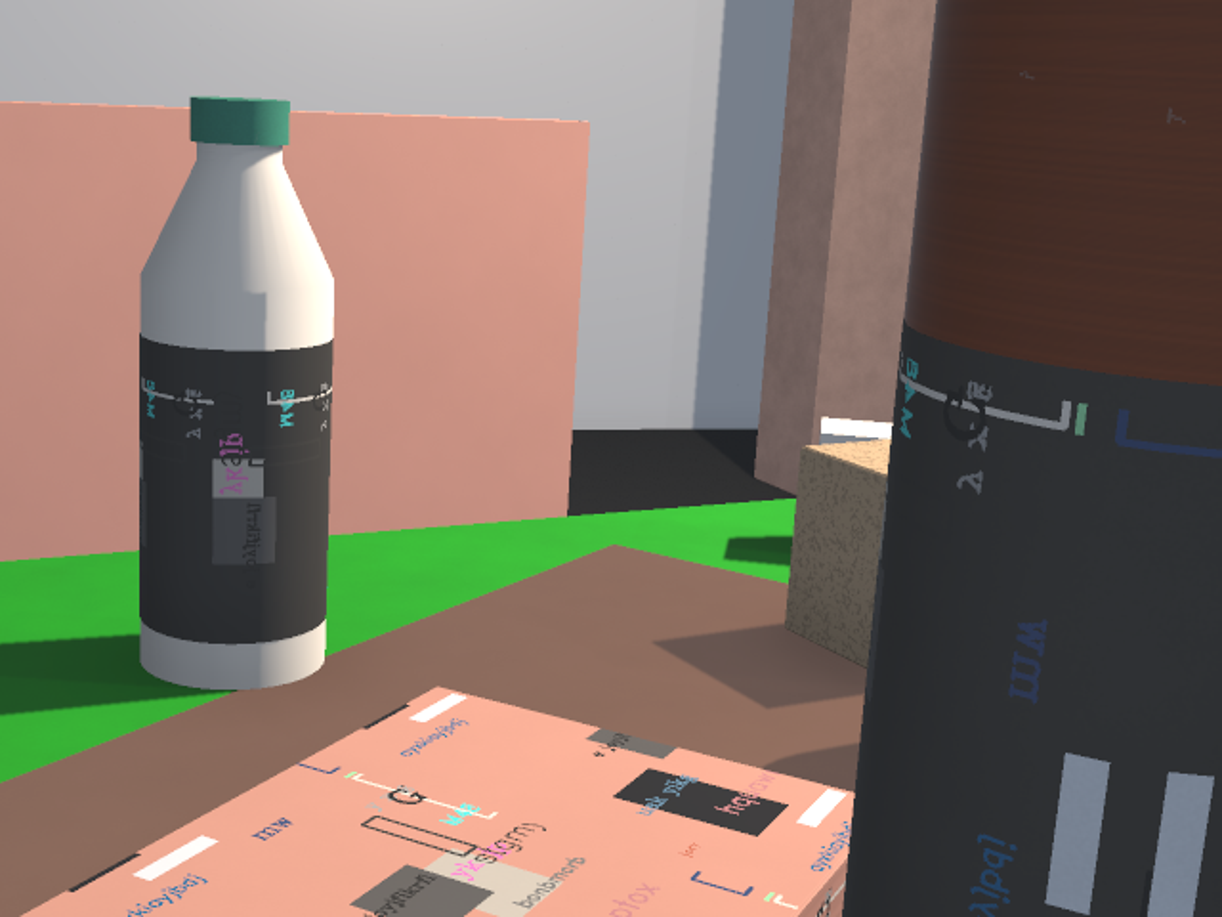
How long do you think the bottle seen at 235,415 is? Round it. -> 7 inches
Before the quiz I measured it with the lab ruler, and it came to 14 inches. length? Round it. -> 14 inches
